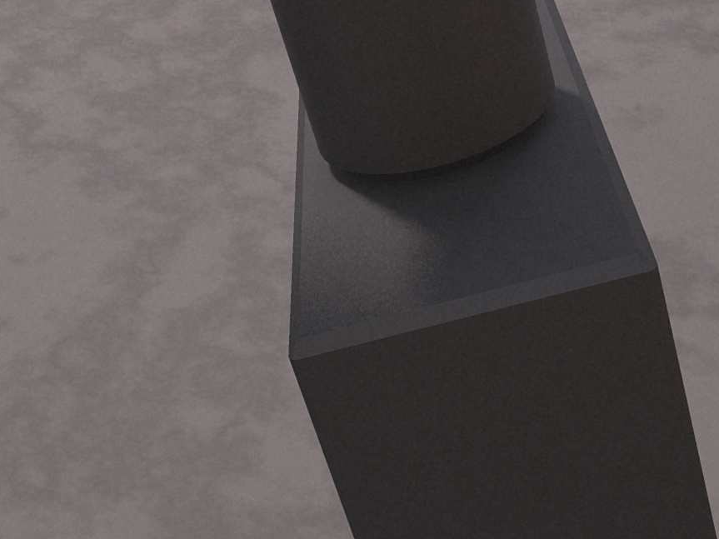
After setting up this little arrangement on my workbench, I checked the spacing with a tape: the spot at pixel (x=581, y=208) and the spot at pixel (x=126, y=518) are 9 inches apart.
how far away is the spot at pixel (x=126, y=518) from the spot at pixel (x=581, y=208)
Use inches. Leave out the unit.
9
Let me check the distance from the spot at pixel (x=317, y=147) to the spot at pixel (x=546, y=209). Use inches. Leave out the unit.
1.4
